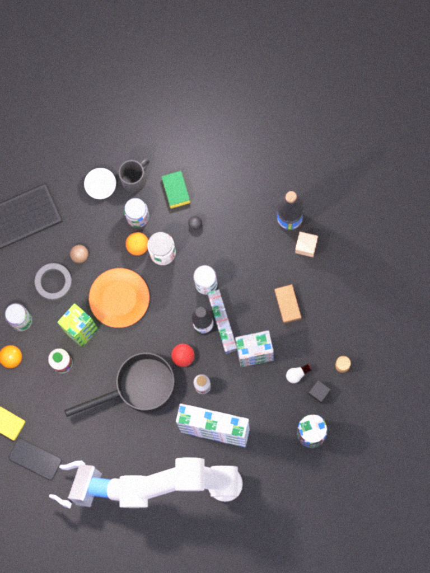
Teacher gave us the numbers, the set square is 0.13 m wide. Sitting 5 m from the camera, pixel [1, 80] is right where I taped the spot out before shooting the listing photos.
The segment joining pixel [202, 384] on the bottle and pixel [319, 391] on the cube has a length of 0.35 m.
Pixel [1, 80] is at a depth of 5 m.
